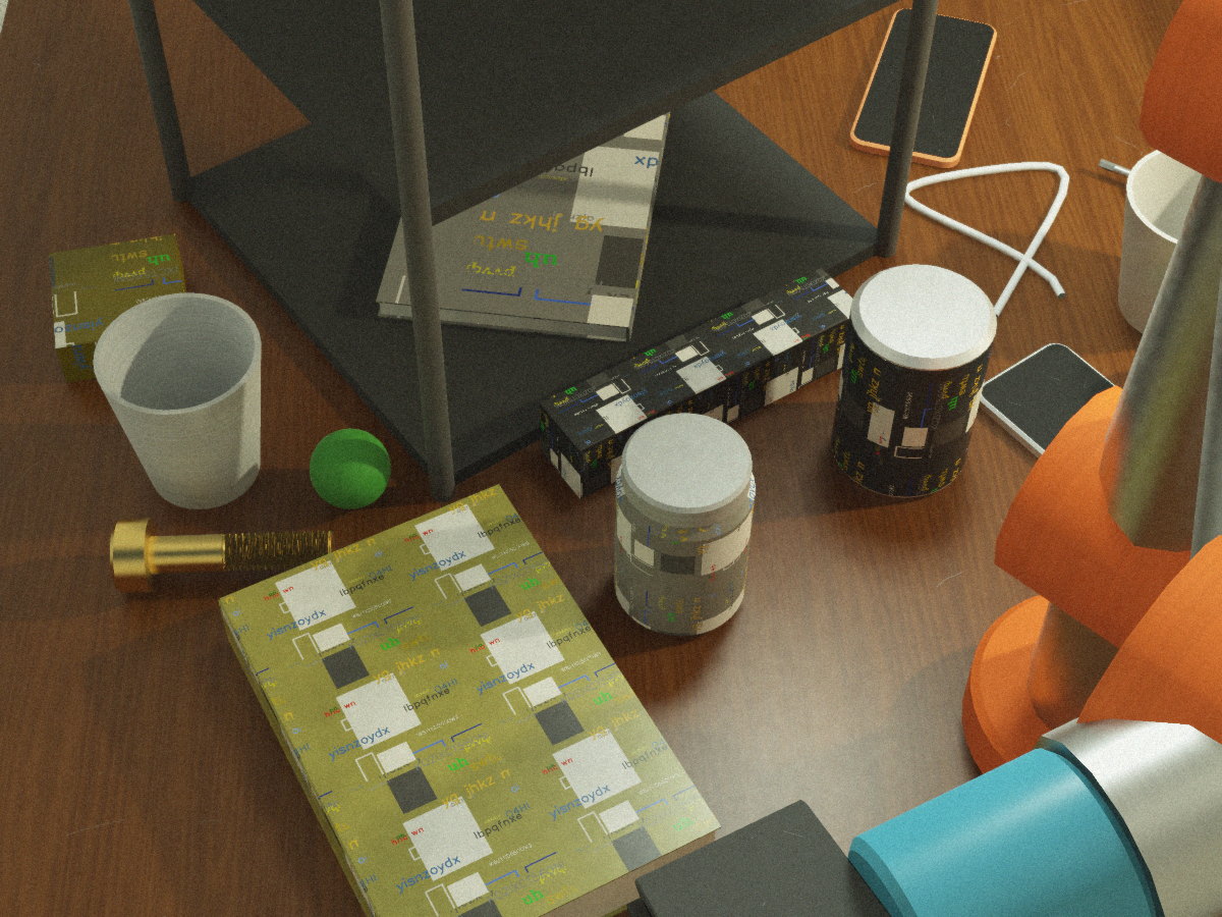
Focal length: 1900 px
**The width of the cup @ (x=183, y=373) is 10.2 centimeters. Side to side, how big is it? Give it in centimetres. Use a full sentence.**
For the cup @ (x=183, y=373), the width is 10.2 centimeters.

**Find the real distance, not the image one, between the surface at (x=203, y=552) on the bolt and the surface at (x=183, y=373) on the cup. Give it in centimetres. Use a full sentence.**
A string stretched from the surface at (x=203, y=552) on the bolt to the surface at (x=183, y=373) on the cup would measure 15.1 centimeters.

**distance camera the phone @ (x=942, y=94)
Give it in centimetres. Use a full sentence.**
The scene depth at the phone @ (x=942, y=94) is 165.1 centimeters.

